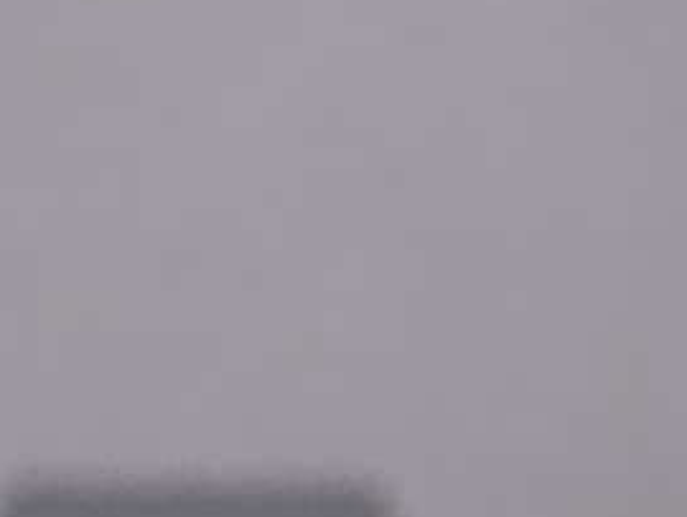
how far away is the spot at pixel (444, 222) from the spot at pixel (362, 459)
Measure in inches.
Looks like 1.9 in.
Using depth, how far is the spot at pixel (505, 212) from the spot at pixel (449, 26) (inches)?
My estimate is 1.3 in.
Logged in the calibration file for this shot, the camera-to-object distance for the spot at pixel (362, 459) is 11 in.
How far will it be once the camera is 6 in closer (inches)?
It works out to 5 in.
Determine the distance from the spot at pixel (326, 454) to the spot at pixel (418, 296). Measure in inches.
1.4 in
